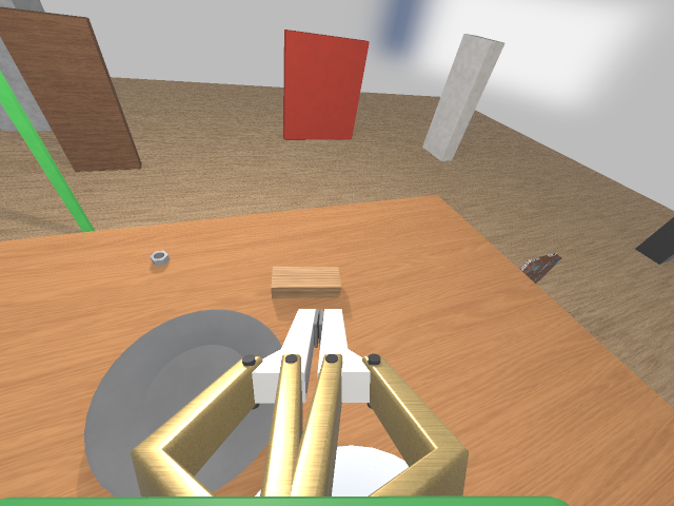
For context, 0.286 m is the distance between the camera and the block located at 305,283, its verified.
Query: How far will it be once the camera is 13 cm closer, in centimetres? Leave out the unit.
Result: 15.6
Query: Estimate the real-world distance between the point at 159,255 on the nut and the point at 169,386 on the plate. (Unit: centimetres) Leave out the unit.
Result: 15
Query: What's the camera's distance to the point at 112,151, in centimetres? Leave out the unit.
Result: 147.7
